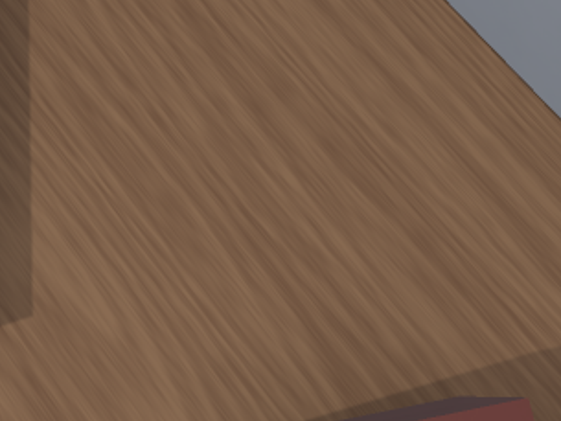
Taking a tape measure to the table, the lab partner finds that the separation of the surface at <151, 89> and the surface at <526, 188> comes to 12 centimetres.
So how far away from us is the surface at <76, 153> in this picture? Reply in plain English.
The surface at <76, 153> is at a depth of 21.9 centimetres.
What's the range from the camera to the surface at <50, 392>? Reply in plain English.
The surface at <50, 392> sits 20.3 centimetres from the camera.
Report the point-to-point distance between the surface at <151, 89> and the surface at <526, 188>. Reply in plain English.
The vector from the surface at <151, 89> to the surface at <526, 188> has a length of 12 centimetres.
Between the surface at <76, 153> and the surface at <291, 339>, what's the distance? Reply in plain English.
The 3D distance between the surface at <76, 153> and the surface at <291, 339> comes to 8.4 centimetres.
